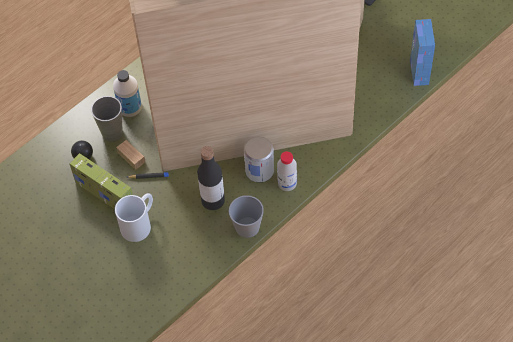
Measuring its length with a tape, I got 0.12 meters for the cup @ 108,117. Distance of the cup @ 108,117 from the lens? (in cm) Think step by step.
Physical span ≈ 12.0 cm (your figure)
Opposite edges: (105, 96), (107, 140)
Span in the image = √((107 − 105)² + (140 − 96)²) = 44 px
Focal length ≈ 1160 px
Depth = focal length × physical span ÷ span in the image = 1160 × 12.0 ÷ 44 = 316.4 cm
